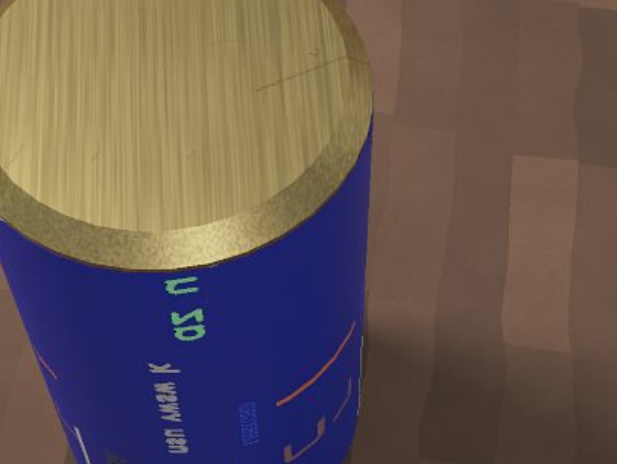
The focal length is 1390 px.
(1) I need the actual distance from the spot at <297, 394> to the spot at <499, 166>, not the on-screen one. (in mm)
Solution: 123 millimeters
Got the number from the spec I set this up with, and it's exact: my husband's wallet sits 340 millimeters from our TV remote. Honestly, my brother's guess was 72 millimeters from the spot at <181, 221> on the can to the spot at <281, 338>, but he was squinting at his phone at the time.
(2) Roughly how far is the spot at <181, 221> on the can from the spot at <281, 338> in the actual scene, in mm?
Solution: 38 millimeters
